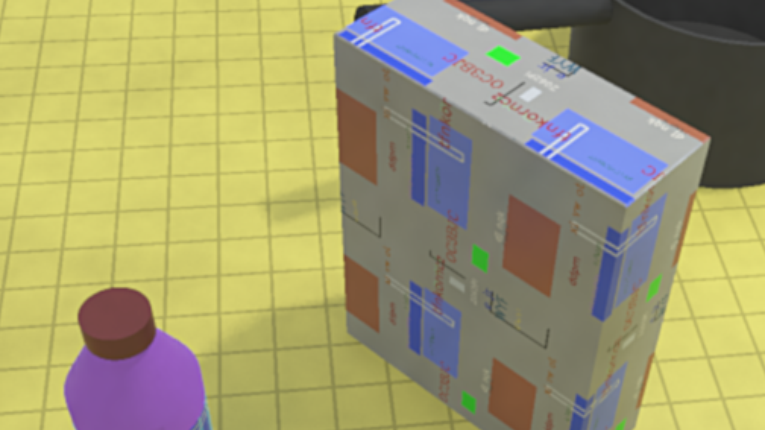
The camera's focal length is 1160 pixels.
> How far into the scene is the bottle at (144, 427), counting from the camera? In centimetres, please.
49.9
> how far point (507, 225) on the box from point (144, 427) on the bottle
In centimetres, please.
18.1
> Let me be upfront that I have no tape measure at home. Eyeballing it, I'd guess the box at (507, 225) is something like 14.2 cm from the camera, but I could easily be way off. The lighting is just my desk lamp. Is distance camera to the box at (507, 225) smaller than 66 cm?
yes
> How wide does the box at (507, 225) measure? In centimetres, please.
18
